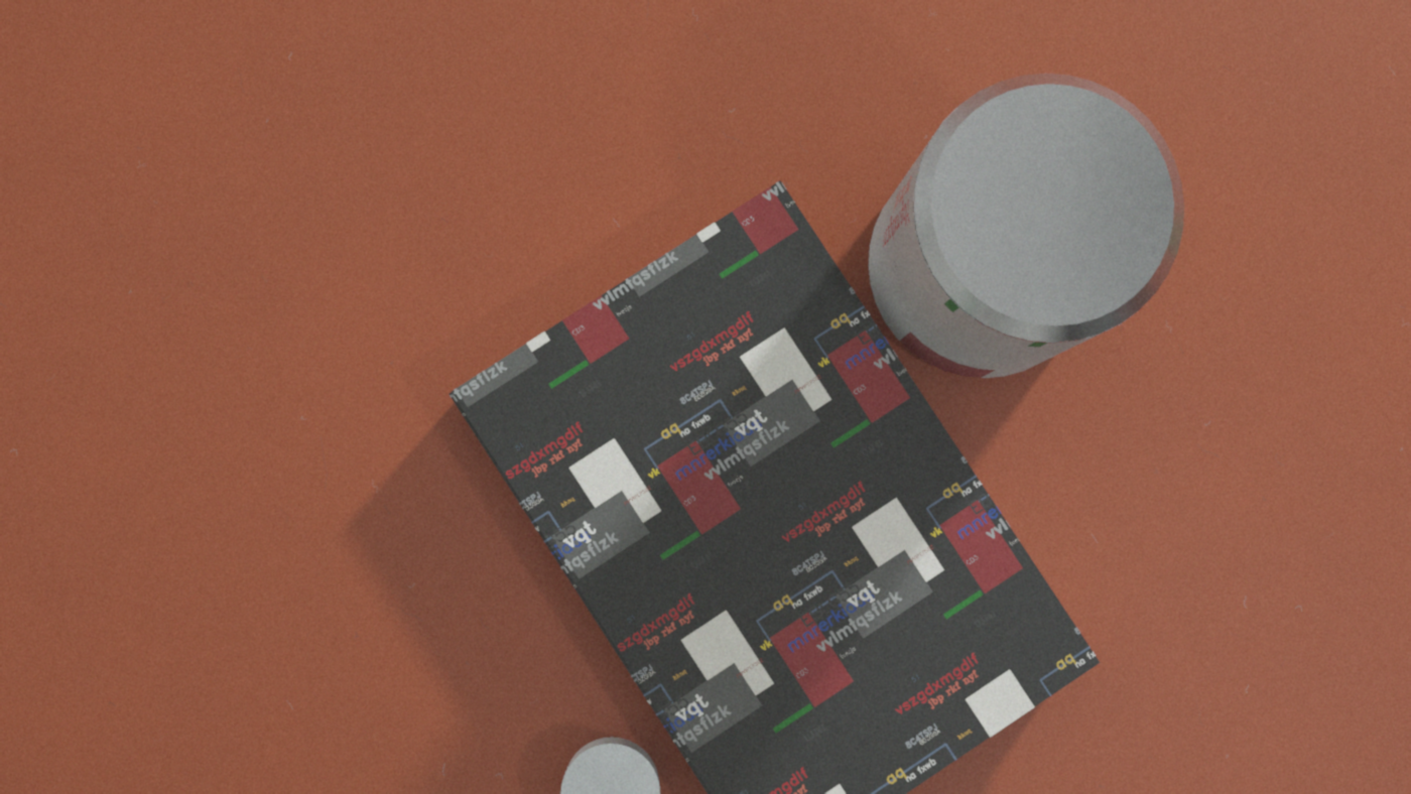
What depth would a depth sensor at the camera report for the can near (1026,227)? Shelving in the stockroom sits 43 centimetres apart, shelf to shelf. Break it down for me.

Actual size: about 7.2 cm
Edges: (961, 104), (1080, 342)
Size in the image = sqrt((1080 - 961)^2 + (342 - 104)^2) = 266 px
Focal length: about 1870 px
Depth = focal length * actual size / size in the image = 1870 * 7.2 / 266 = 50.6 cm
